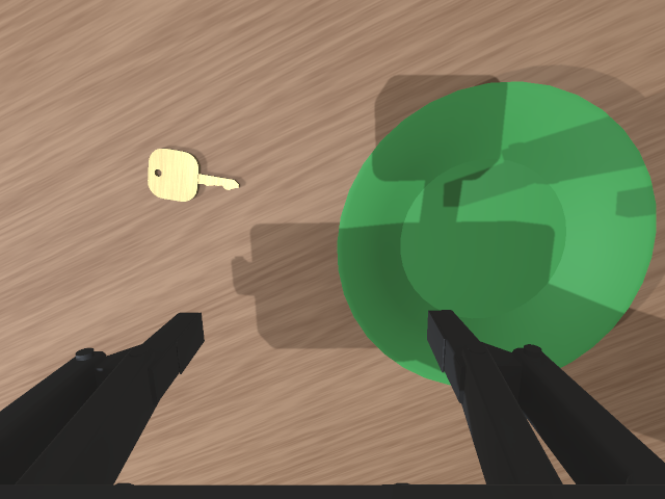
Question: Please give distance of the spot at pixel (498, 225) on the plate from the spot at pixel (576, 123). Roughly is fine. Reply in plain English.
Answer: The distance is about 6cm.

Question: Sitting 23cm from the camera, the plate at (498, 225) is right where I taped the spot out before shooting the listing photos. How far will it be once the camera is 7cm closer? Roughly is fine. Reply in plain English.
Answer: That would be 16cm.

